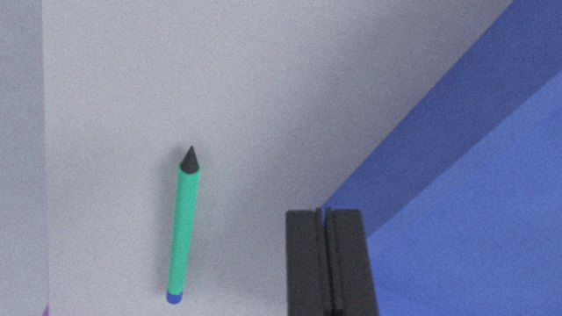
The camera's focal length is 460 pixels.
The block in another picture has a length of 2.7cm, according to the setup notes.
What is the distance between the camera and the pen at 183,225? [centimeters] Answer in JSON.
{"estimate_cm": 20.2}
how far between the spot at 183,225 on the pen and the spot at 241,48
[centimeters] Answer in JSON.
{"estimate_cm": 8.9}
